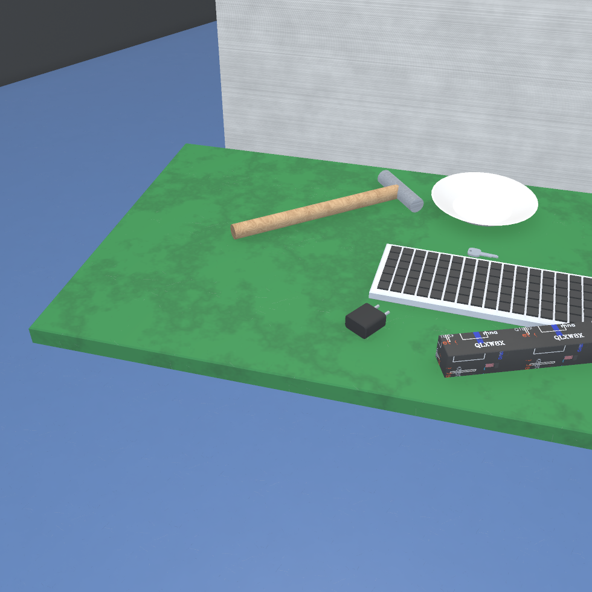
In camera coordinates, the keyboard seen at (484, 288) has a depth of 1038 mm.
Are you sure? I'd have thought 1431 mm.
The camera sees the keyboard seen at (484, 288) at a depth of 1038 mm.
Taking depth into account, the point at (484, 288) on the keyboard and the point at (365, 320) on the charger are 193 mm apart.
